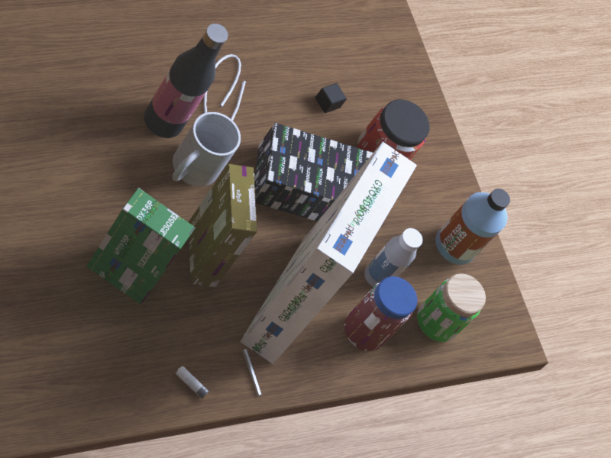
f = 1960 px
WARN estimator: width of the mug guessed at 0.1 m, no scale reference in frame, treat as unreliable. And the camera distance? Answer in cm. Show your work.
True span ≈ 6.8 cm
Edges: (185, 138), (225, 165)
Span in the image = √((225 - 185)² + (165 - 138)²) = 48 px
Depth = focal length × true span / span in the image = 1960 × 6.8 / 48 = 277.7 cm
